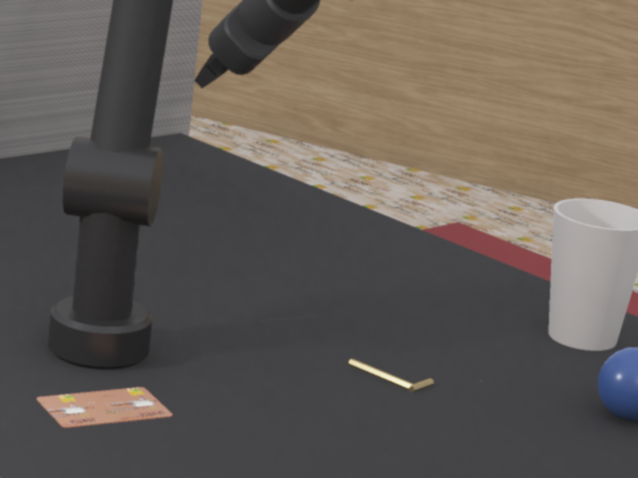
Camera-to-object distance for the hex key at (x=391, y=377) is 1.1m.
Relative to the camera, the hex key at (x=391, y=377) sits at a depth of 1.1m.
